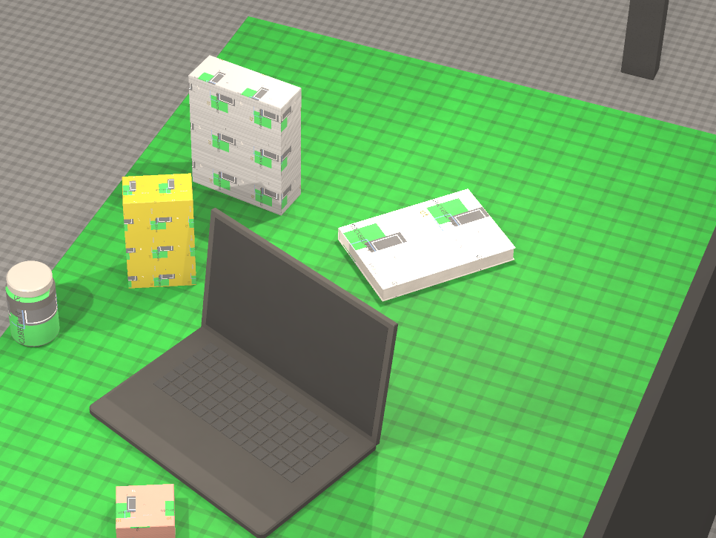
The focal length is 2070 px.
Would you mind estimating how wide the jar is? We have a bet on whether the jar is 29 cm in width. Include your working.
Depth ≈ 288.0 cm
Endpoints: (7, 306), (56, 300)
Apparent size = √((56 - 7)² + (306 - 300)²) = 49 px
True size = depth × apparent size / focal length = 288.0 × 49 / 2070 = 6.8 cm
